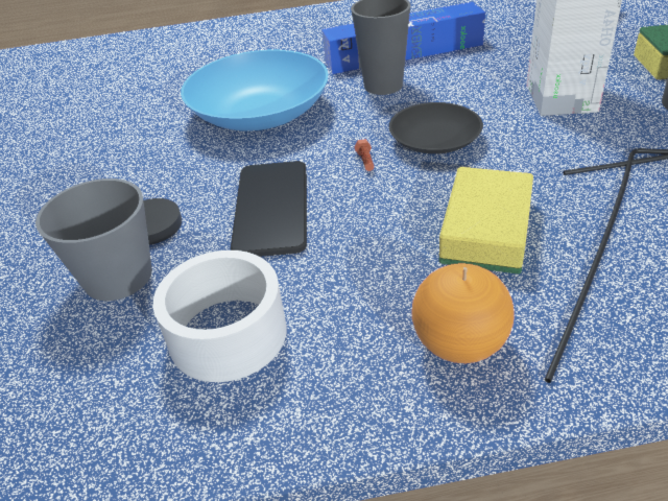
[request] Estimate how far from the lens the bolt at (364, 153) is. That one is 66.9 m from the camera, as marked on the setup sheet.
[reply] That 66.9 m doesn't fit this picture. I'd estimate 66.9 cm.
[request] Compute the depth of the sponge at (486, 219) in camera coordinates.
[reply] 54.1 cm
